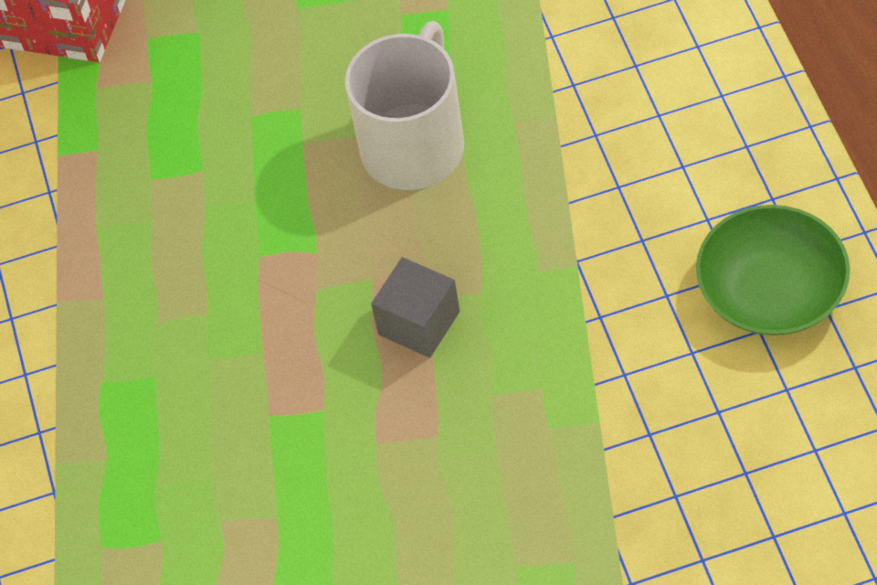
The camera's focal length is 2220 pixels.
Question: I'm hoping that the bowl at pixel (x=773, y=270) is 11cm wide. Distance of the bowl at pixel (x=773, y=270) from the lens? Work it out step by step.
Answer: Actual span ≈ 11.0 cm
Edges: (696, 270), (850, 270)
Span in the image = 850 − 696 = 154 px
Distance = focal length × actual span / span in the image = 2220 × 11.0 / 154 = 158.6 cm
